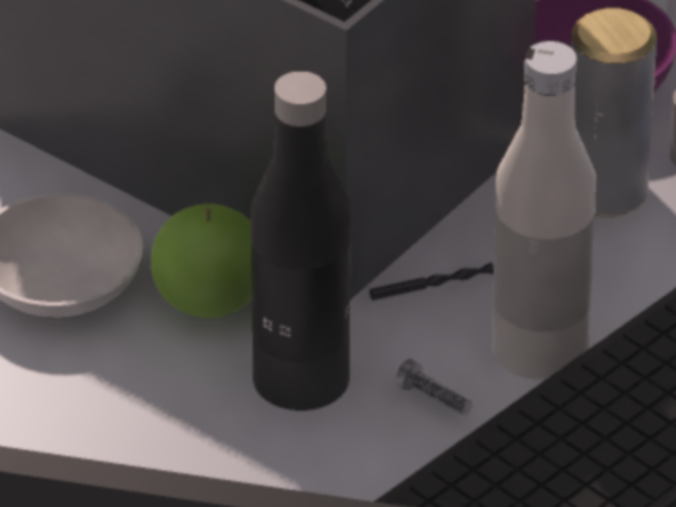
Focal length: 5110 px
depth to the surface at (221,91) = 10.4 ft
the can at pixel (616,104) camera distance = 10.5 ft
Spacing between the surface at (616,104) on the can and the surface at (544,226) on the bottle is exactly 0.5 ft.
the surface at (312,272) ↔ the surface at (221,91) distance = 0.5 ft
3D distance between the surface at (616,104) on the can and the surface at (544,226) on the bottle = 0.5 ft
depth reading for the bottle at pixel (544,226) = 9.5 ft
